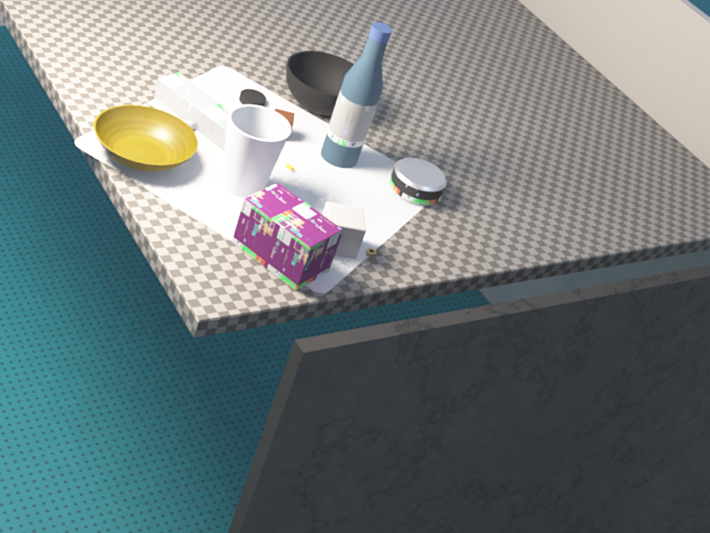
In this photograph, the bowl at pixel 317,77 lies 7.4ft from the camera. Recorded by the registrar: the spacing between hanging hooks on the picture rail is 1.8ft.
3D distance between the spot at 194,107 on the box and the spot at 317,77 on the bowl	1.1ft
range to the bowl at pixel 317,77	7.4ft
